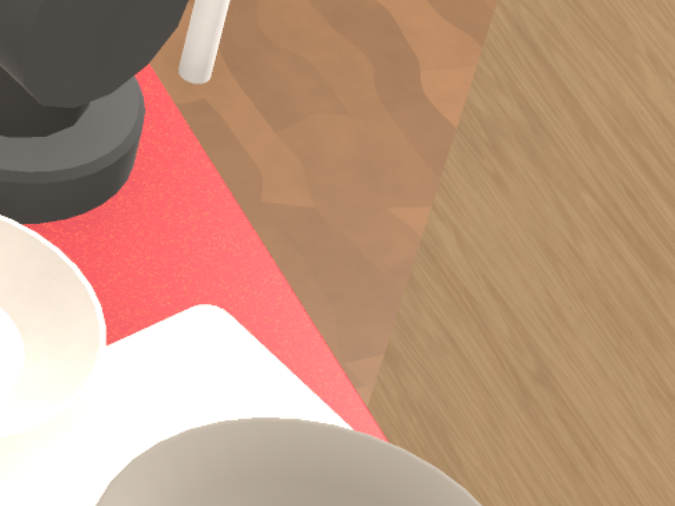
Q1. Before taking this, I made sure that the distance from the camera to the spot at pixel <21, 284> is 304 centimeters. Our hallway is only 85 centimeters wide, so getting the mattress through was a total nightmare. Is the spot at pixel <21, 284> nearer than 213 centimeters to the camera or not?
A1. no

